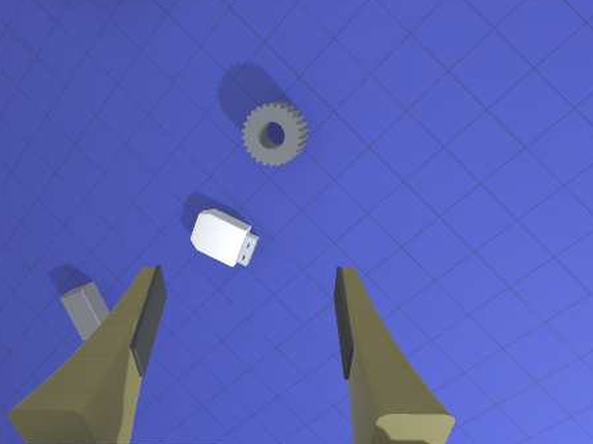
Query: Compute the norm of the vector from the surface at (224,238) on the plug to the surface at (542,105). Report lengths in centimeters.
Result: My estimate is 17.5 centimeters.
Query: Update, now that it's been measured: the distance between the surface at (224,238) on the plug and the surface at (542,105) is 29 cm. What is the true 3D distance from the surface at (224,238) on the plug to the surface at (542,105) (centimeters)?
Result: I get 29 centimeters.
